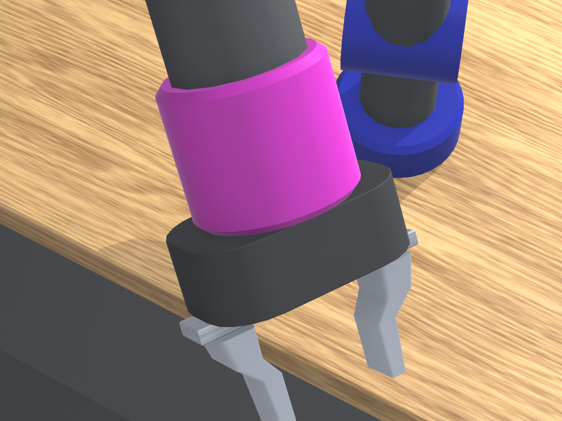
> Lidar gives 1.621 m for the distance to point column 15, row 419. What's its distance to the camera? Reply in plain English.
The distance from the camera to point column 15, row 419 is 1.621 m.
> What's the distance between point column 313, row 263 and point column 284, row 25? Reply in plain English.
Between point column 313, row 263 and point column 284, row 25, the distance is 0.069 m.
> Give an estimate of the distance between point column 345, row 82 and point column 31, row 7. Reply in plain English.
A string stretched from point column 345, row 82 to point column 31, row 7 would measure 0.199 m.
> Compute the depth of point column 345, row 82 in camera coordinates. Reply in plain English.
The distance between the lens and point column 345, row 82 is 0.854 m.
